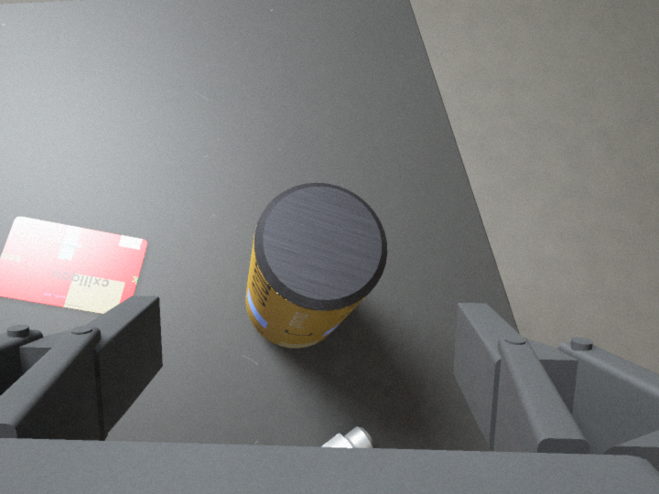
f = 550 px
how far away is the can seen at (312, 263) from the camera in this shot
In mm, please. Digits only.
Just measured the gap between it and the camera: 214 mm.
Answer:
214
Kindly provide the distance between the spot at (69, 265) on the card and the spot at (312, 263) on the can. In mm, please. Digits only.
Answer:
157
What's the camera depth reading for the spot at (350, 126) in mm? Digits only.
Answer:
356
